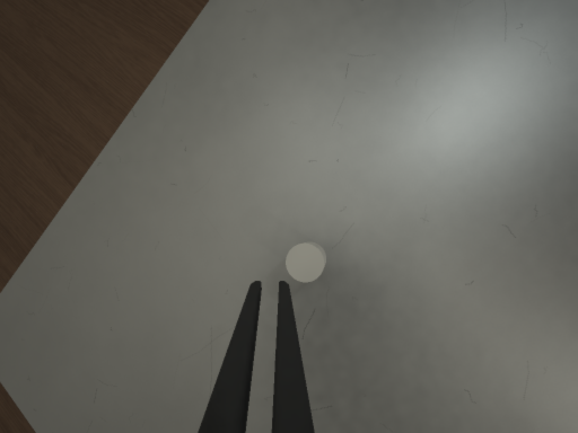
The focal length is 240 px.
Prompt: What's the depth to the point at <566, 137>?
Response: About 11.4 centimetres from the camera.

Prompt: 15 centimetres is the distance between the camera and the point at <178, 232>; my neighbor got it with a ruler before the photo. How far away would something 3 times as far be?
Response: That comes to 45 centimetres.

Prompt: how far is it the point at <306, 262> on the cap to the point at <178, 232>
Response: 8.6 centimetres

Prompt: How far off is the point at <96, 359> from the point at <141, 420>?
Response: I get 4.7 centimetres.

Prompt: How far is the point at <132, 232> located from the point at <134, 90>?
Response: Straight line: 147.7 centimetres.

